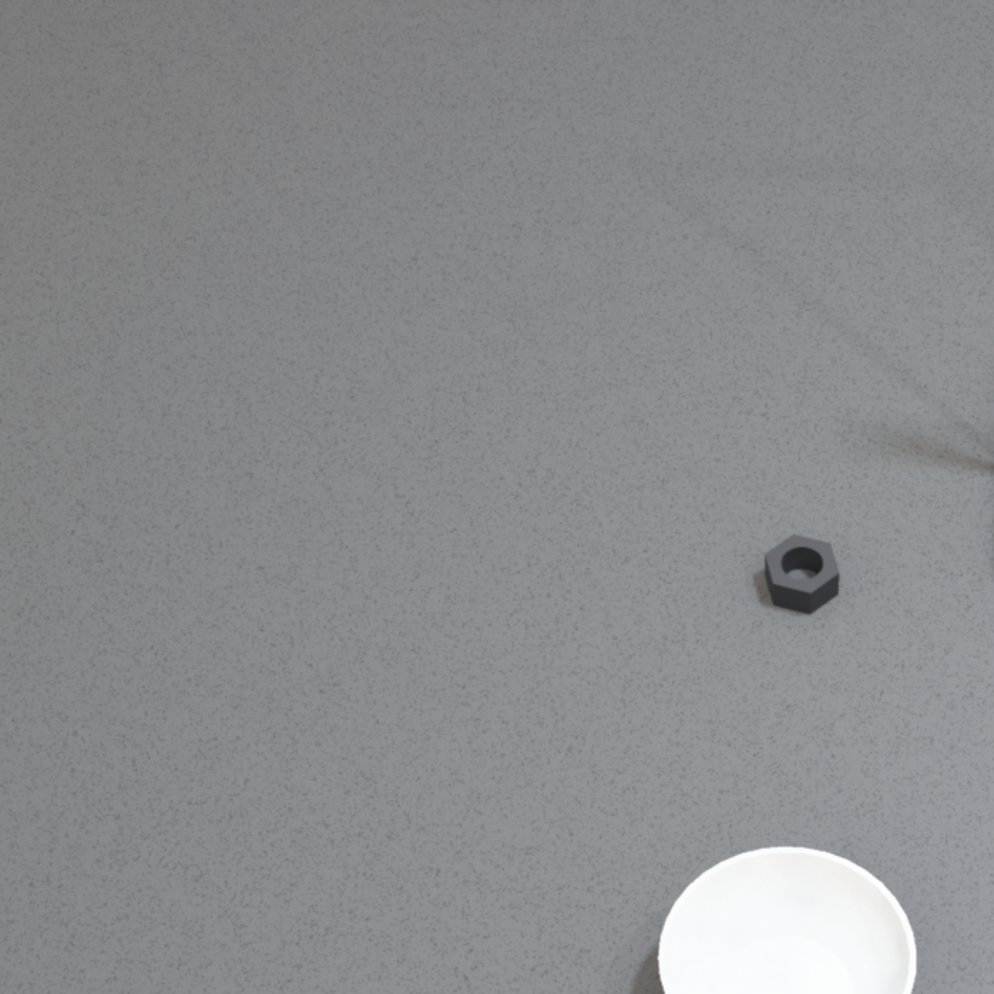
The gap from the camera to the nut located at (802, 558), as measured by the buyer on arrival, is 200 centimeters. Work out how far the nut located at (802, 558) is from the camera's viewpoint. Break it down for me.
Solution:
Distance ≈ 200.0 cm, as given
No estimate is needed, so the answer is 200.0 cm.
